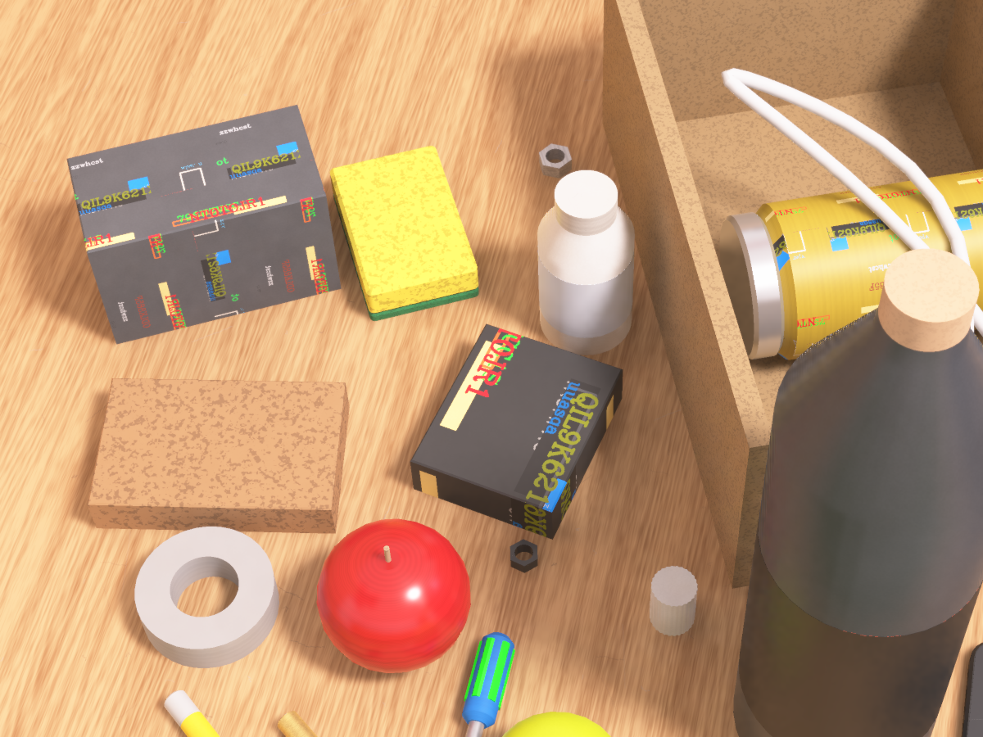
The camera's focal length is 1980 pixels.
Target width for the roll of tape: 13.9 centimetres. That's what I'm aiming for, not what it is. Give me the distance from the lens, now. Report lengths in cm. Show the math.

Actual size ~ 6.4 cm
Edges: (139, 615), (274, 580)
Size in pixels = sqrt((274 - 139)**2 + (615 - 580)**2) = 139 px
Distance from the camera = focal length * actual size / size in pixels = 1980 * 6.4 / 139 = 91.2 cm
